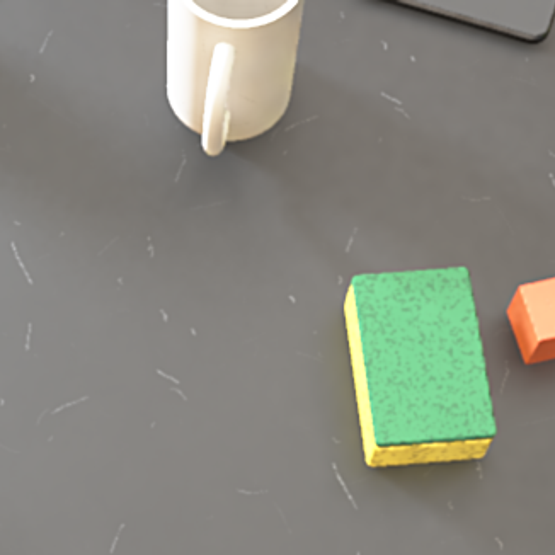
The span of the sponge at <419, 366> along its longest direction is 9.8 centimetres.
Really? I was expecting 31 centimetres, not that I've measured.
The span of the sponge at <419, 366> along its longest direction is 9.8 centimetres.
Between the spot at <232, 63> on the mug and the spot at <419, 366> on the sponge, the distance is 18 centimetres.
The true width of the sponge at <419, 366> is 6.4 centimetres.
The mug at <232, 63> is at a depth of 83 centimetres.
